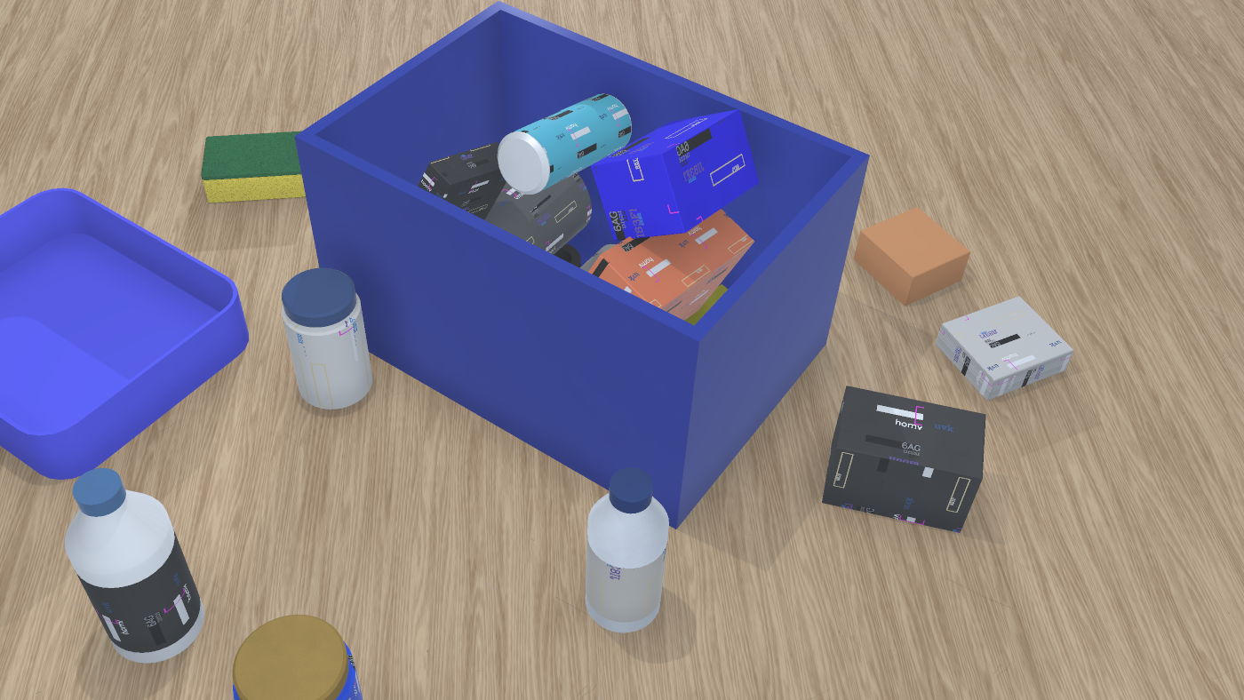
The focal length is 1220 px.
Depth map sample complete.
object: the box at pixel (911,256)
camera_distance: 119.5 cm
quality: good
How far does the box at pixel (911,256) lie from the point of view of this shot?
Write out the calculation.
Distance ≈ 119.5 cm (from the question)
There's nothing to calculate: the depth is 119.5 cm.
